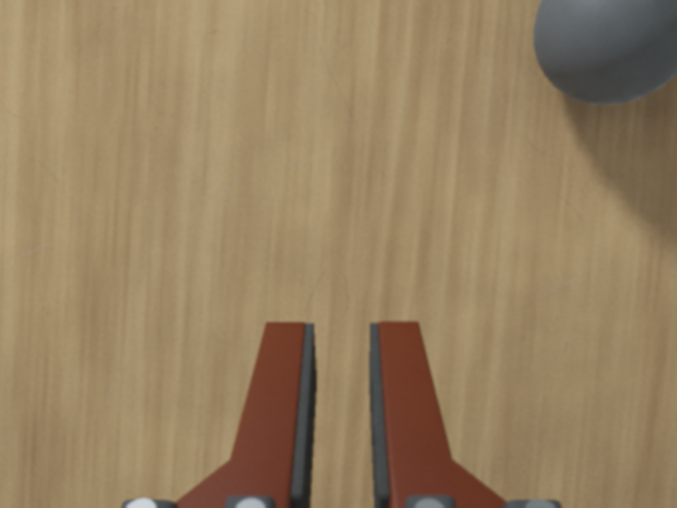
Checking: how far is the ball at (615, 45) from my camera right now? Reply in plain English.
0.123 m.
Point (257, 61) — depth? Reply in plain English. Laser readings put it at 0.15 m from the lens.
The depth is 0.15 m.
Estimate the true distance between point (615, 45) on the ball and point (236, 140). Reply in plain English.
0.094 m
